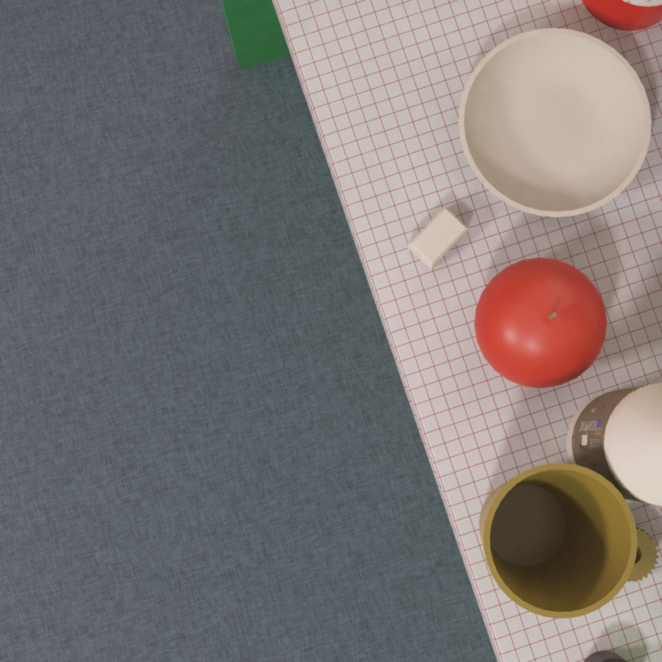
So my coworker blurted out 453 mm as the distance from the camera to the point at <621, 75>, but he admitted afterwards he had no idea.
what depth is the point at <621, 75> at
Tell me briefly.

Around 676 mm.

